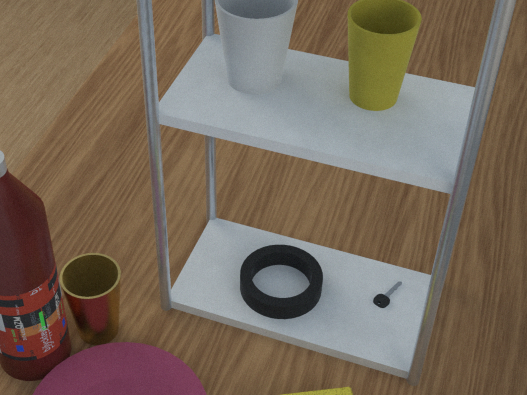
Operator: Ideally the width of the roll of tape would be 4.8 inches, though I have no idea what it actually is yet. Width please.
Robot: Close to 4 inches.
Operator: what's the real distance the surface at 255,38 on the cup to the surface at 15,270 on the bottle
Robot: 13.5 inches
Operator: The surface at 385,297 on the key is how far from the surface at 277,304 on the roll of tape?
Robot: Around 5.6 inches, point to point.
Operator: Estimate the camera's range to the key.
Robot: I'd say 43.8 inches.
